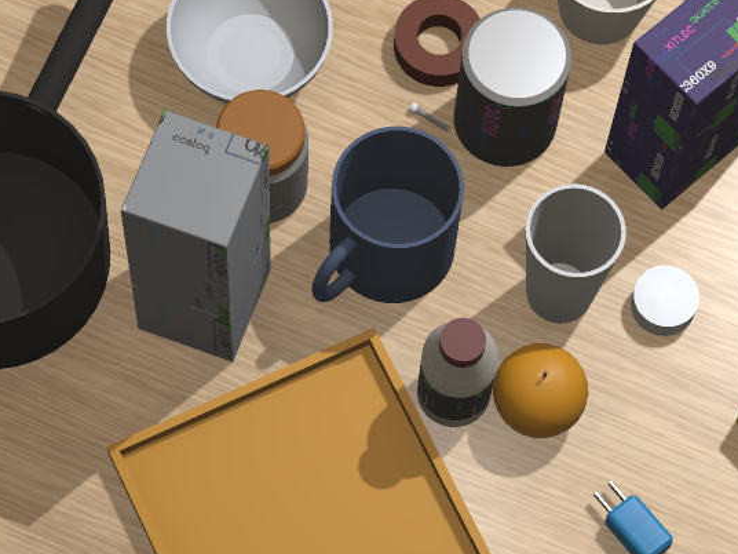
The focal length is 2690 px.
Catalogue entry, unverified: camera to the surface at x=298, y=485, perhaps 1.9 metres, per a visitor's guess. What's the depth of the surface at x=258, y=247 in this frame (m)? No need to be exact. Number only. 1.8
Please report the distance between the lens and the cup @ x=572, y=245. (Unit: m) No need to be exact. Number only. 1.9
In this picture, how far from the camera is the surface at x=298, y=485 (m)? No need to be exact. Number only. 1.8
